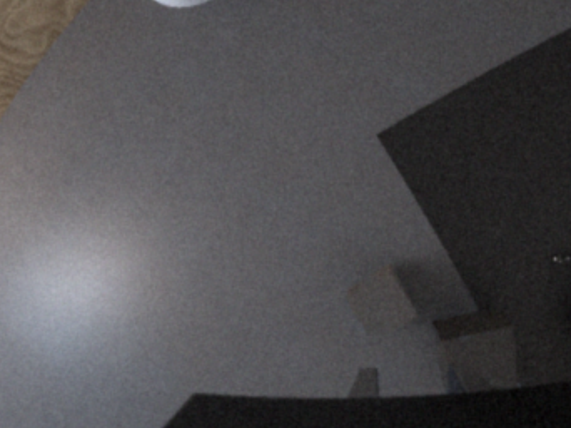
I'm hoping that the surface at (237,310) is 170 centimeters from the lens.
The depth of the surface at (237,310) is 25.6 centimeters.
